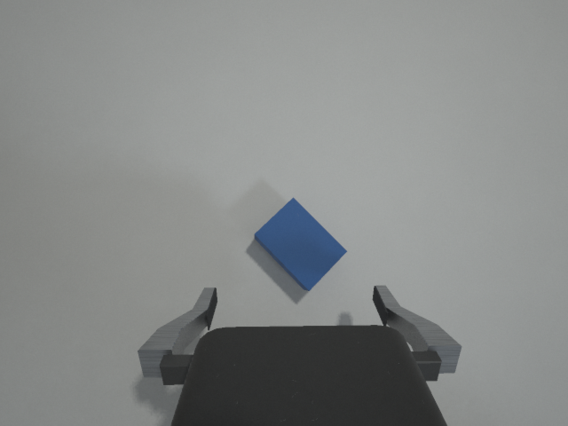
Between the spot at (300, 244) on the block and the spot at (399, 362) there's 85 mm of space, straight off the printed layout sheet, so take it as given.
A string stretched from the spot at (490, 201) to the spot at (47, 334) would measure 260 mm.
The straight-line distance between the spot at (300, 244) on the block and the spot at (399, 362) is 85 mm.
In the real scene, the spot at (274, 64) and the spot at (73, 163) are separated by 133 mm, point to point.
